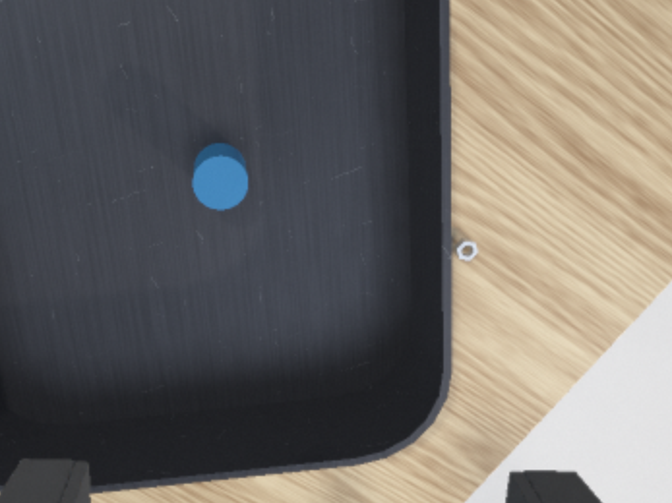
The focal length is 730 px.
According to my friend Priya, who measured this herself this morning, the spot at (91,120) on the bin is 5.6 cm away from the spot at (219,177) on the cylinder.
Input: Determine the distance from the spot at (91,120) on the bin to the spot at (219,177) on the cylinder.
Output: I'll go with the given 5.6 cm.
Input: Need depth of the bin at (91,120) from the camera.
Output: The camera is 26.7 cm from the bin at (91,120).
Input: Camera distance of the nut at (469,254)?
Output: 31.2 cm from the camera.
